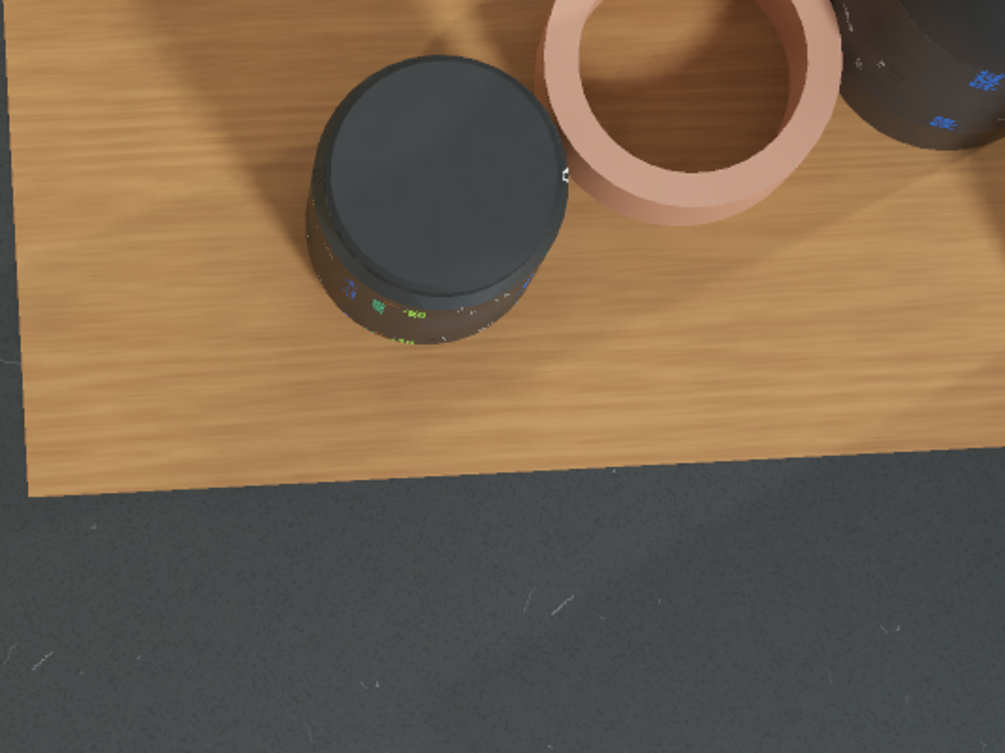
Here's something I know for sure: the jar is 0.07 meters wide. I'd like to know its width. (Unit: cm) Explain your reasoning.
Physical span ≈ 7.0 cm (your figure)
There's nothing to calculate: the width is 7.0 cm.
